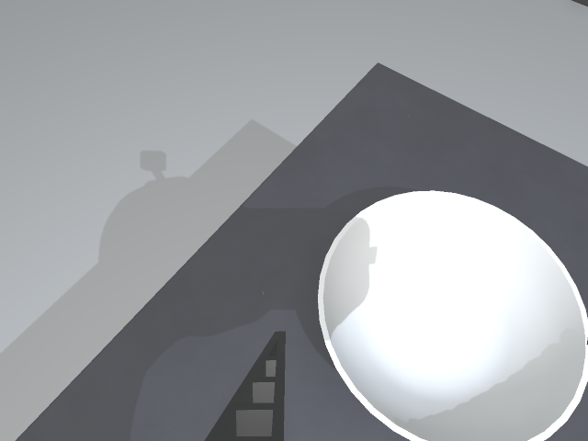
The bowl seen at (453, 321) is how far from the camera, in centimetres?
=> approx. 25.5 centimeters
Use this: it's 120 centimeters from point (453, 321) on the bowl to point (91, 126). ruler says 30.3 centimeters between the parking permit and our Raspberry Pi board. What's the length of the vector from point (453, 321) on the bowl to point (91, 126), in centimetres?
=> 120 centimeters
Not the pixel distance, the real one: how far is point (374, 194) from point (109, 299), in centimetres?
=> approx. 81.6 centimeters
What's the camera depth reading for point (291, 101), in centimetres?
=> approx. 122.3 centimeters
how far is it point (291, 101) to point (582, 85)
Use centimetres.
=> approx. 92.6 centimeters
